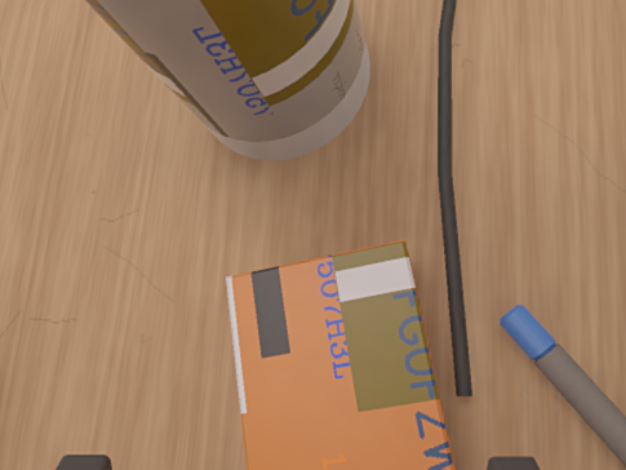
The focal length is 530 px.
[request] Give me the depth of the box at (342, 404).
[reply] 12.6 centimeters
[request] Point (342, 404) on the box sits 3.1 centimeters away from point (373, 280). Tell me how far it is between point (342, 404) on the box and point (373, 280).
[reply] 3.1 centimeters
